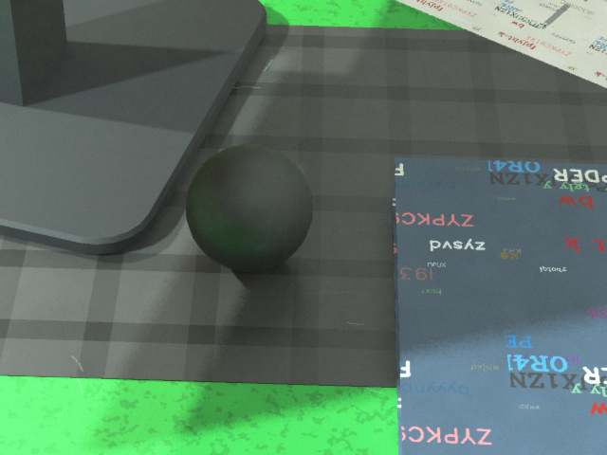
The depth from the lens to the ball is 0.653m.
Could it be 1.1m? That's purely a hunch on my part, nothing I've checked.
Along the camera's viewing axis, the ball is 0.653m out.
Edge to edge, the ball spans 0.055m.
